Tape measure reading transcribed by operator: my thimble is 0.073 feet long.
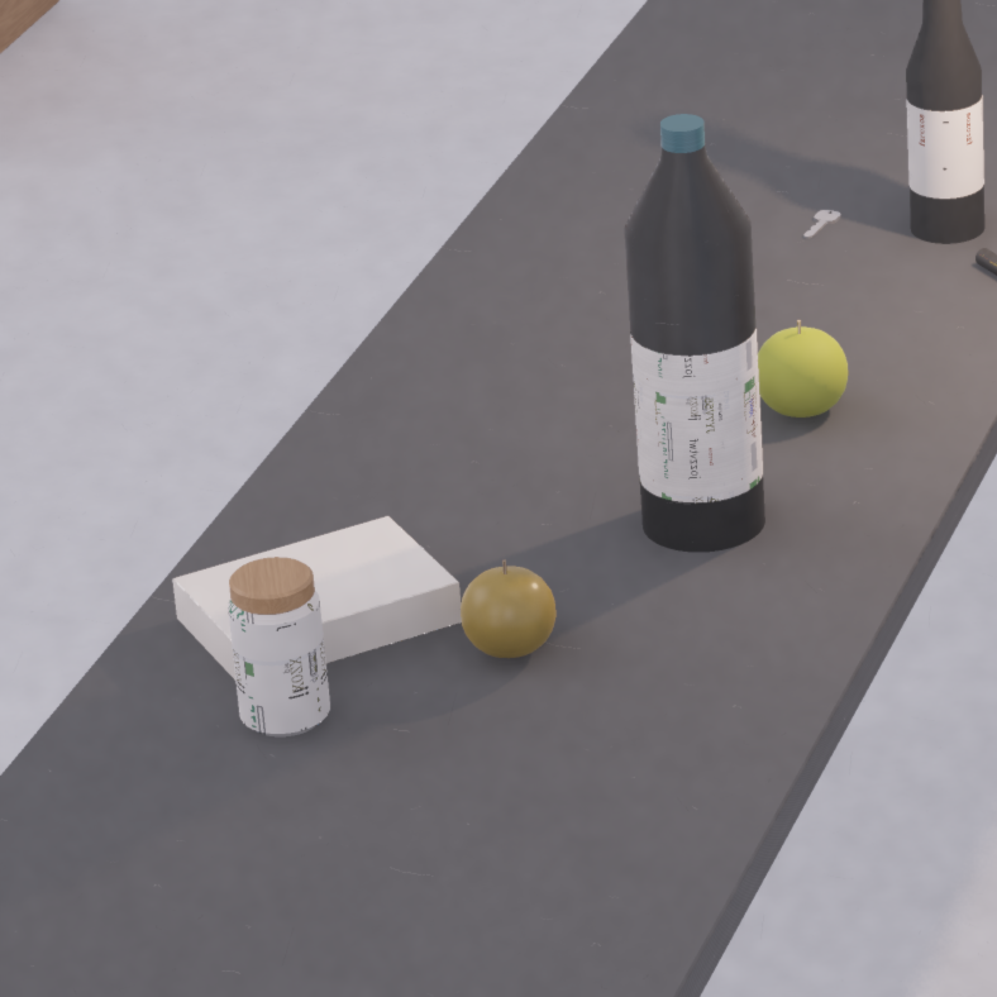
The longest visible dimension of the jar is 0.4 feet.
